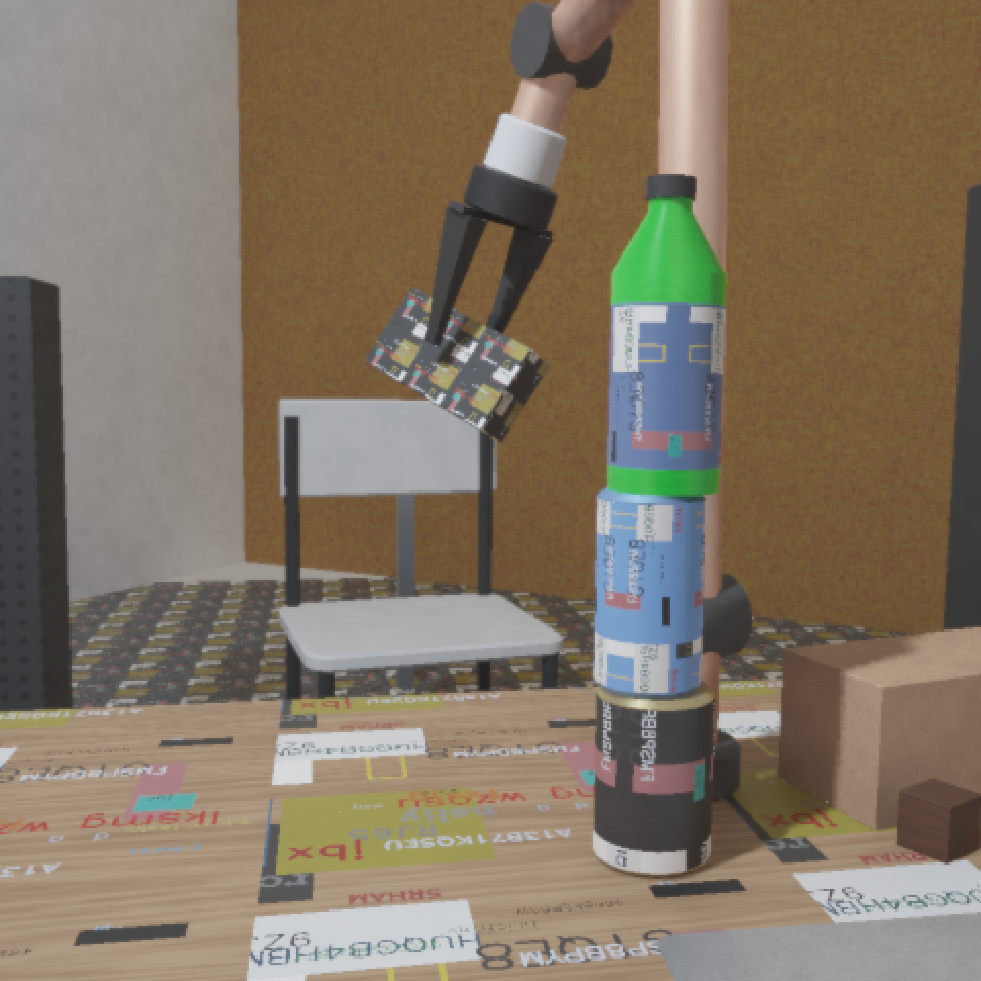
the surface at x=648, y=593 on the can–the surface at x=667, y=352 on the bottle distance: 14 cm
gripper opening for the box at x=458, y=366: 8 cm
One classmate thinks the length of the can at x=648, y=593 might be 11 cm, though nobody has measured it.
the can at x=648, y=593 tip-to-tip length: 12 cm
